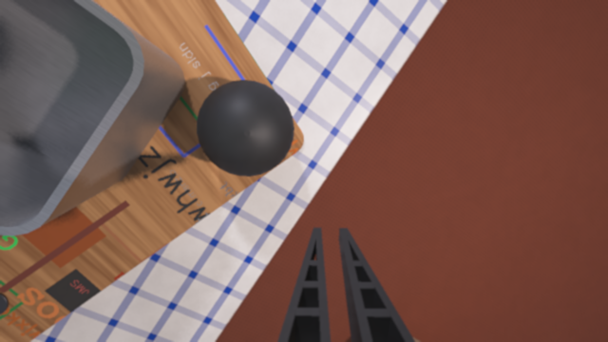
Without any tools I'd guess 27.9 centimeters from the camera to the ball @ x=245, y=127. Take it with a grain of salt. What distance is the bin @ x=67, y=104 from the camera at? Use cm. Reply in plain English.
Measured from the camera, the bin @ x=67, y=104 is 19.9 centimeters away.
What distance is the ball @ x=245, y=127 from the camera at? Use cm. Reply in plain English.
Relative to the camera, the ball @ x=245, y=127 sits at a depth of 16.5 centimeters.
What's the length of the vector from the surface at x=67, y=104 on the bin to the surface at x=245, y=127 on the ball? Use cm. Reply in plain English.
Straight-line distance, the surface at x=67, y=104 on the bin to the surface at x=245, y=127 on the ball: 13.9 centimeters.
